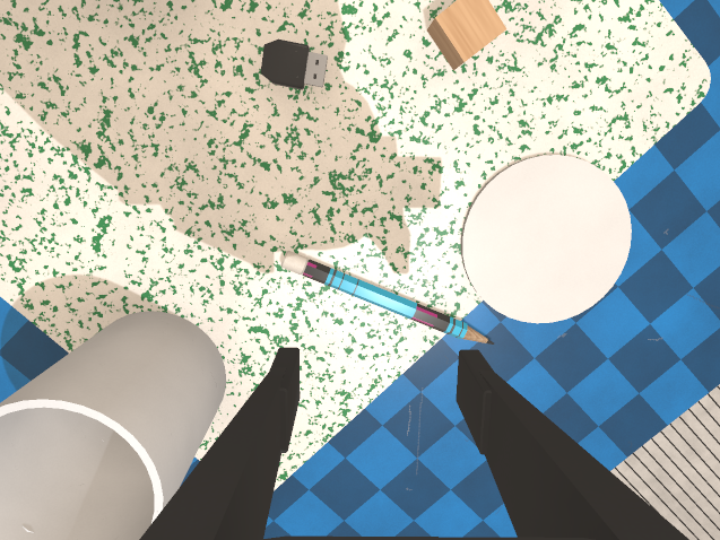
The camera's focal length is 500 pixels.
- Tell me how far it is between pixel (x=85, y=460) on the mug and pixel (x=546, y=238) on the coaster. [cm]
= 25
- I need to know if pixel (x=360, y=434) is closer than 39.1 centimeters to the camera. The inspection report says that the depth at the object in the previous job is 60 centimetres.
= Yes.
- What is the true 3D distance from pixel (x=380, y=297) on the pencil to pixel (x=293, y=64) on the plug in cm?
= 11.8
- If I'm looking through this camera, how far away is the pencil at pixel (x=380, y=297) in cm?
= 25.6
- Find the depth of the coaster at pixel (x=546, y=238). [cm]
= 25.6
